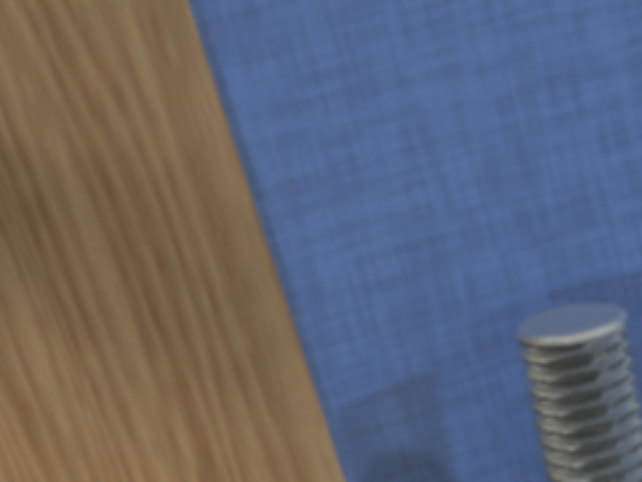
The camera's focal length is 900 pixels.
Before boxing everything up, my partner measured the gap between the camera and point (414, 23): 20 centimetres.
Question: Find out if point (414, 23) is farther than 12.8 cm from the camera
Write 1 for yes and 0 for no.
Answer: 1

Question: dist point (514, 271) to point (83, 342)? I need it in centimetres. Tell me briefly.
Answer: 104 cm

